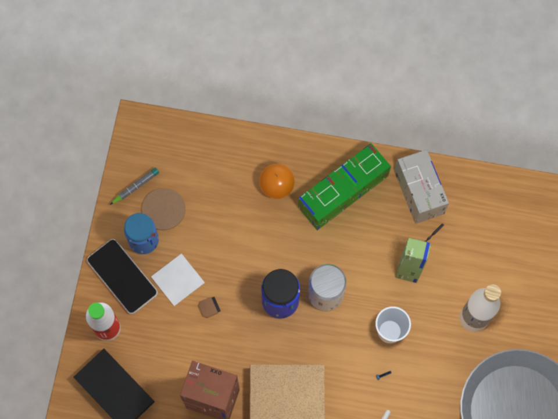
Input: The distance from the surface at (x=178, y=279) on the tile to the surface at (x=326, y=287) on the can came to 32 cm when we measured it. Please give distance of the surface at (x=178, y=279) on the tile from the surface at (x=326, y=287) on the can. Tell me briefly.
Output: Straight line: 32 cm.
